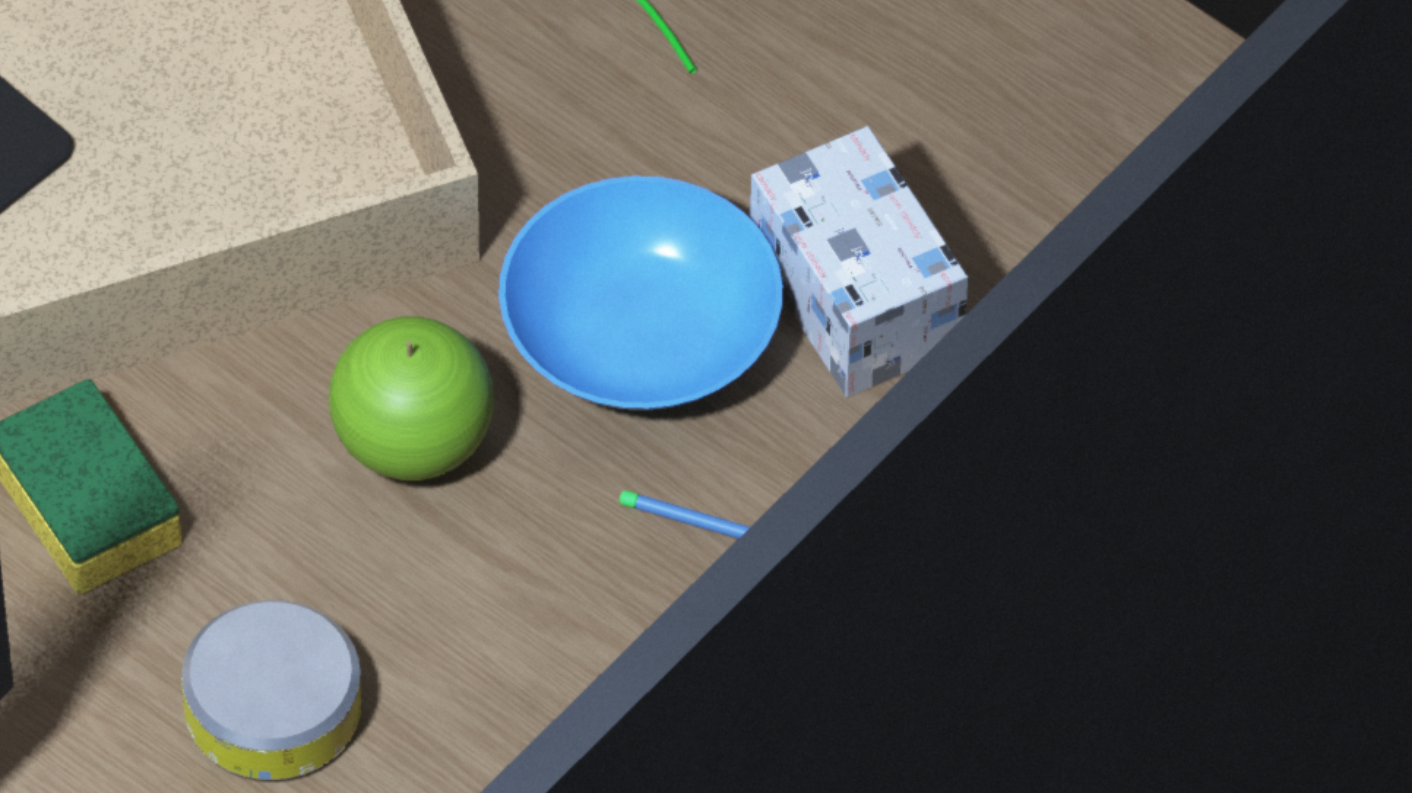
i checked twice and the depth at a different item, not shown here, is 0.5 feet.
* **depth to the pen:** 13.2 feet
